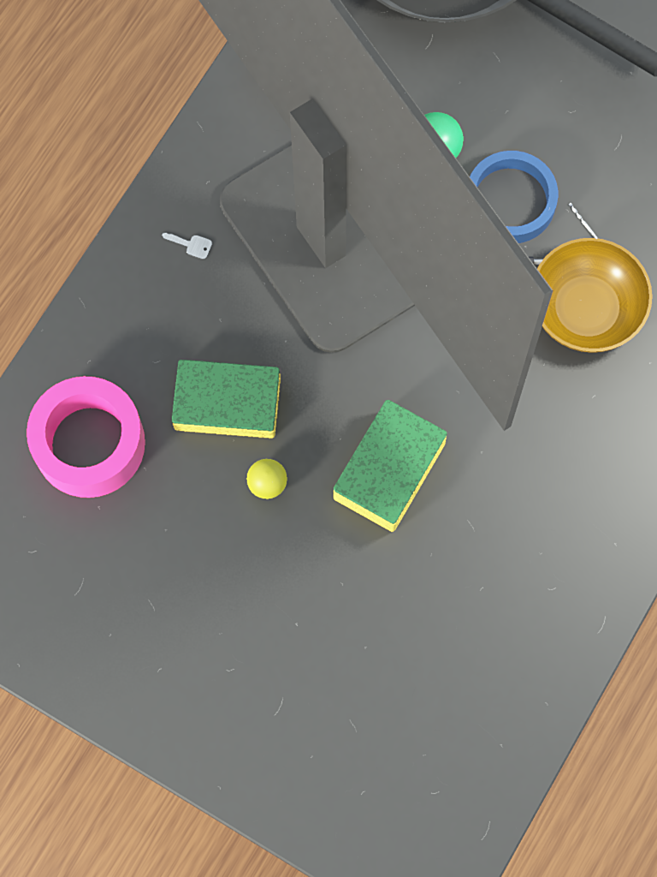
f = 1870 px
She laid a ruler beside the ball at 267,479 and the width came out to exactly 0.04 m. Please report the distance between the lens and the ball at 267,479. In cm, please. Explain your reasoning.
Physical size ≈ 4.0 cm (given)
Edge pixels: (247, 478), (286, 478)
Size in pixels = 286 − 247 = 39 px
Depth = focal length × physical size / size in pixels = 1870 × 4.0 / 39 = 191.8 cm
